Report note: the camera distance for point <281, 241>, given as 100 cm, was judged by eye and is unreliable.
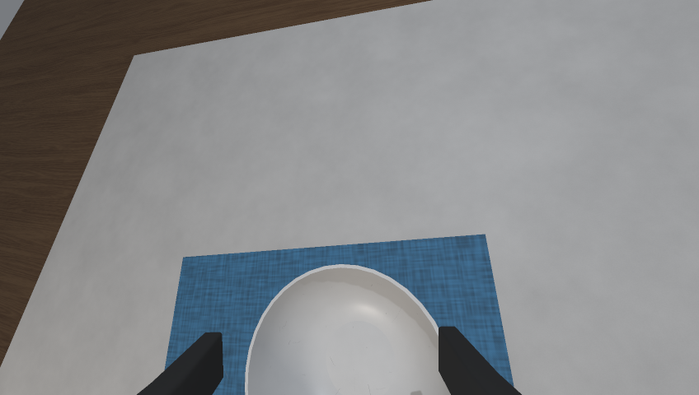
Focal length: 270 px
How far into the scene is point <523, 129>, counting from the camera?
29.3 cm
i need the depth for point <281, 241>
34.1 cm
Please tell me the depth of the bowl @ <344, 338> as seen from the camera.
27.8 cm
